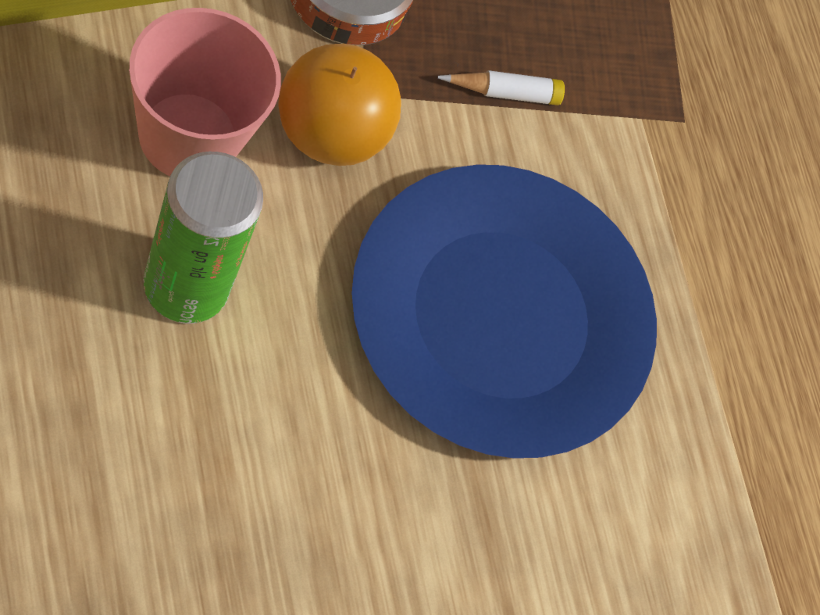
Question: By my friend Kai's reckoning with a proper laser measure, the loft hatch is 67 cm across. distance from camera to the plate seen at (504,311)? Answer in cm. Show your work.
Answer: Actual size: about 20.4 cm
Opposite edges: (392, 199), (616, 423)
Size in pixels = sqrt((616 - 392)^2 + (423 - 199)^2) = 317 px
Focal length: about 1740 px
Depth = focal length * actual size / size in pixels = 1740 * 20.4 / 317 = 112.0 cm
